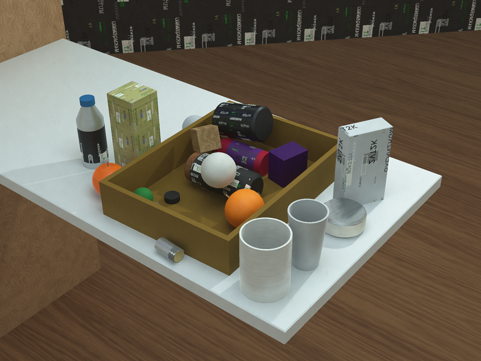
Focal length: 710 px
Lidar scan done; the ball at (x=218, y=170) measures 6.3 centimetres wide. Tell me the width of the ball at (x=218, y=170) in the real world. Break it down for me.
Actual span: about 6.3 cm (given)
No estimate is needed, so the answer is 6.3 cm.
